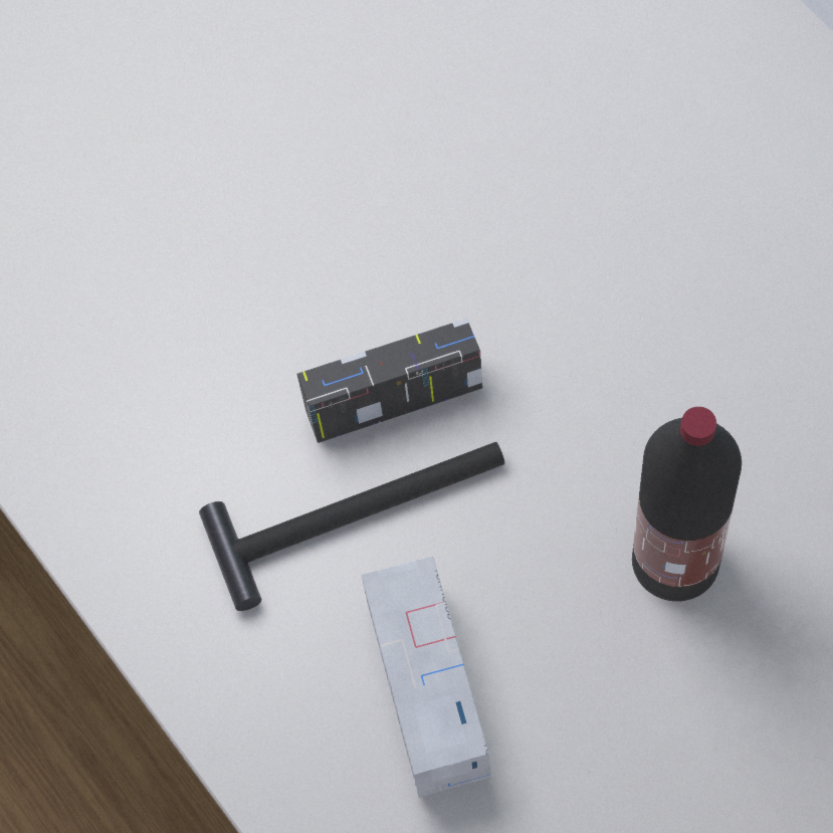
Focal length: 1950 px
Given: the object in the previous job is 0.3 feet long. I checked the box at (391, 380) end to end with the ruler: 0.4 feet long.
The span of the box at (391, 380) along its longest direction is 0.4 feet.
